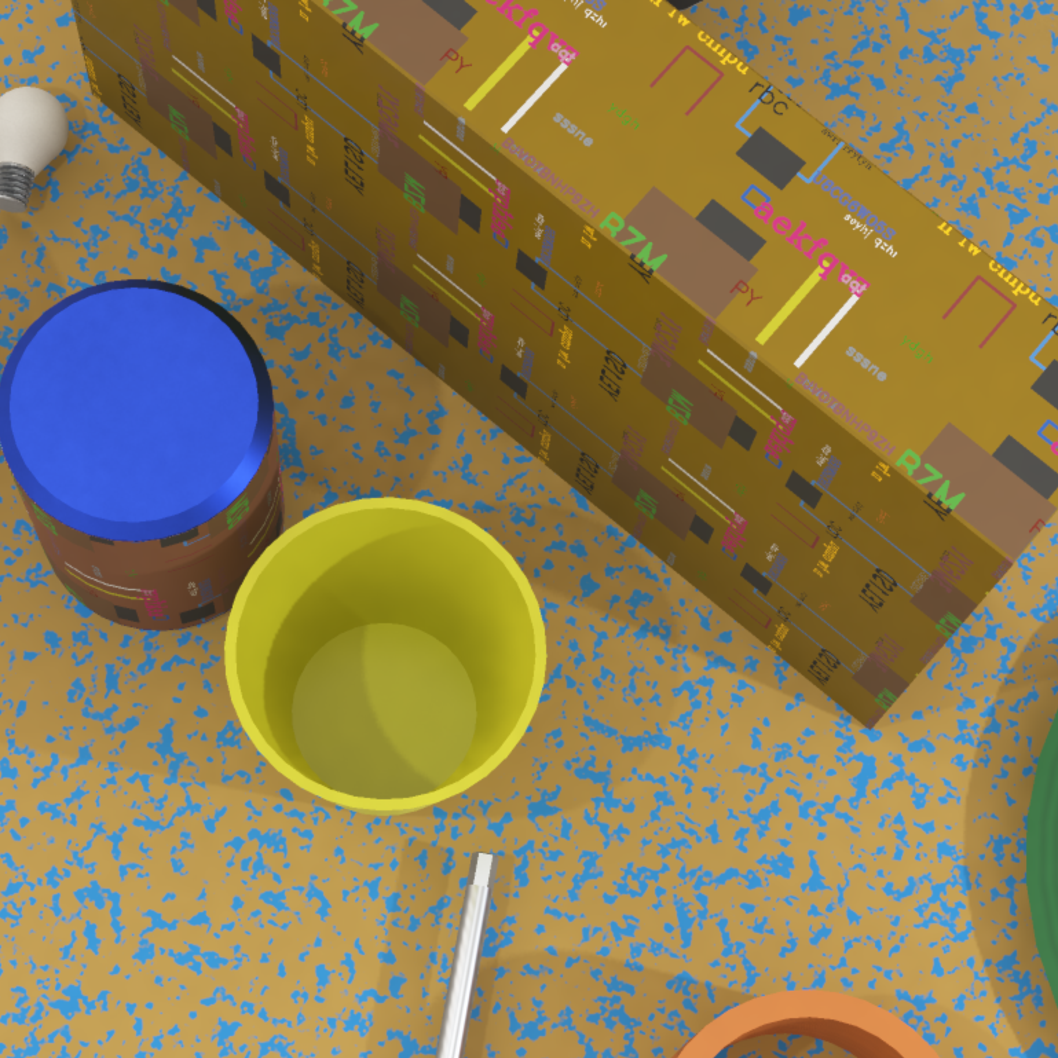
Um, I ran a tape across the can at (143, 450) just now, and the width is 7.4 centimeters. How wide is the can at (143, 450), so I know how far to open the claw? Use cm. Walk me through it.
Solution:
Physical span ≈ 7.4 cm (from the question)
There's nothing to calculate: the width is 7.4 cm.
